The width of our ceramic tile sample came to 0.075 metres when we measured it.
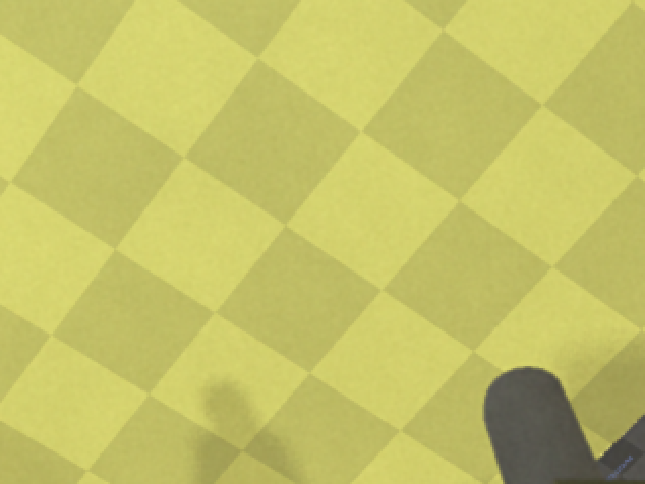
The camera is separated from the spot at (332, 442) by 0.31 metres.
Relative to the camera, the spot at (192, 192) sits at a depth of 0.27 metres.
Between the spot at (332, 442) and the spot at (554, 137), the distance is 0.11 metres.
